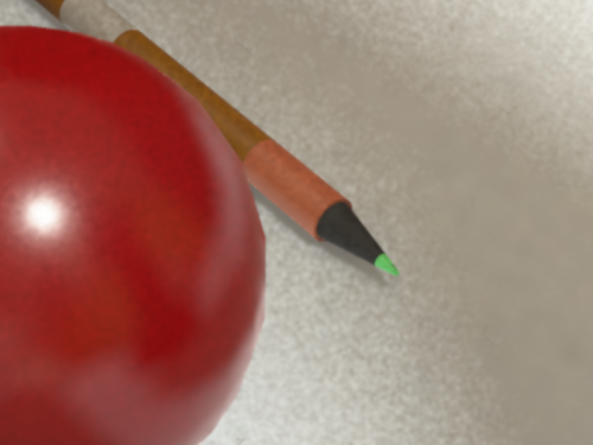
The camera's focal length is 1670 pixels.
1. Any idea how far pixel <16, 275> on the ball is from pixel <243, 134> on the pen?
About 3.4 in apart.
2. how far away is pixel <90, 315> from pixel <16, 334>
Close to 0.3 in.
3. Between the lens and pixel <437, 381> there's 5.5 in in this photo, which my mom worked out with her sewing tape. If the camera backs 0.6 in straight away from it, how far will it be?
It works out to 6.1 in.
